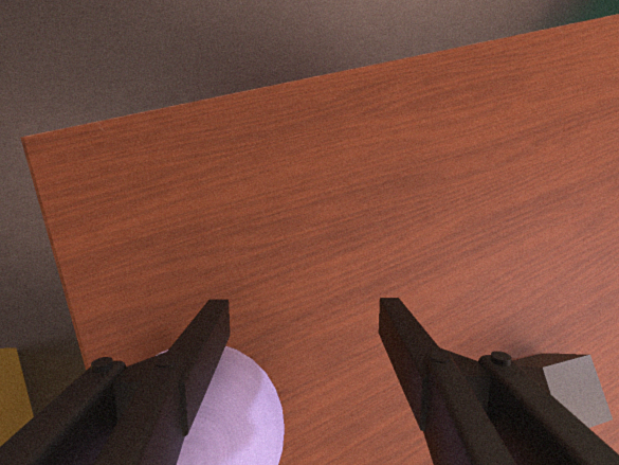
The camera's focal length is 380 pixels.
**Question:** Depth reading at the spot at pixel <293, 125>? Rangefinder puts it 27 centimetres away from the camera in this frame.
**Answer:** Based on your figure, 27 centimetres.

